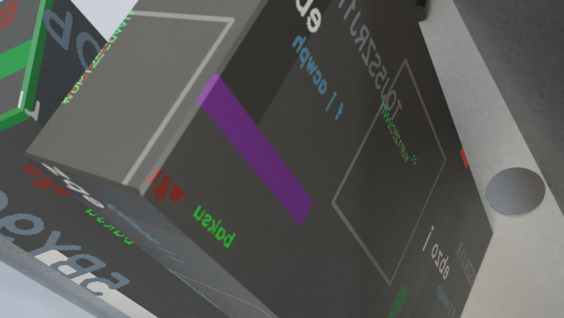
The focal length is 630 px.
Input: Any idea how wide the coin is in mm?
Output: 24 mm
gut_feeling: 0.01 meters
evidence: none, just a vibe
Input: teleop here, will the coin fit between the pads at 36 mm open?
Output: yes
